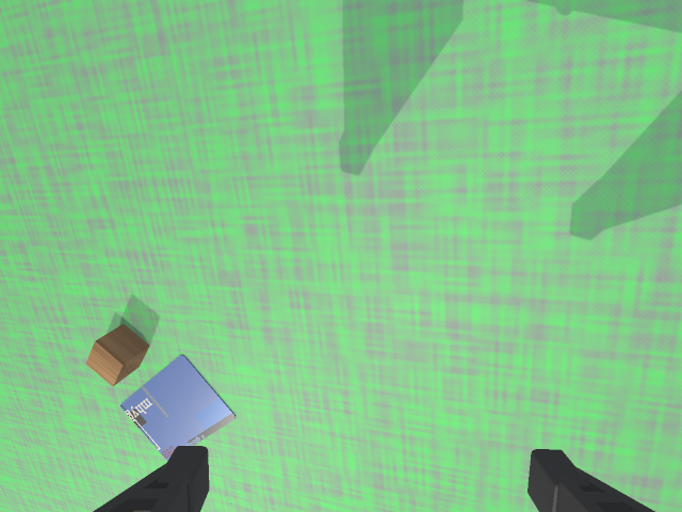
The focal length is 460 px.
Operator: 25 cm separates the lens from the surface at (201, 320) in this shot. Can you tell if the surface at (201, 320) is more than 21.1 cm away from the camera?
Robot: yes
